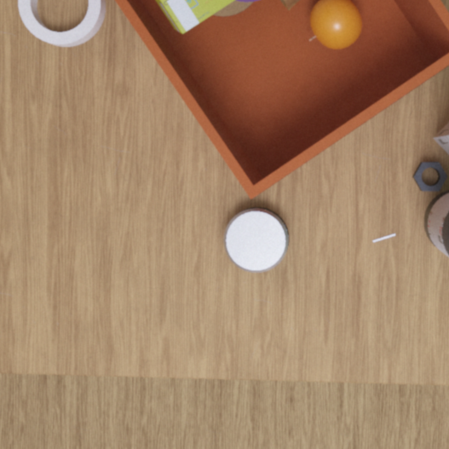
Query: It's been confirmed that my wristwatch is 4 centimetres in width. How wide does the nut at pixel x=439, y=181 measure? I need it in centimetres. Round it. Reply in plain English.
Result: The true width of the nut at pixel x=439, y=181 is 4 centimetres.
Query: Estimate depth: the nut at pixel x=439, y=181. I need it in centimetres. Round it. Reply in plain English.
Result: The depth of the nut at pixel x=439, y=181 is 101 centimetres.
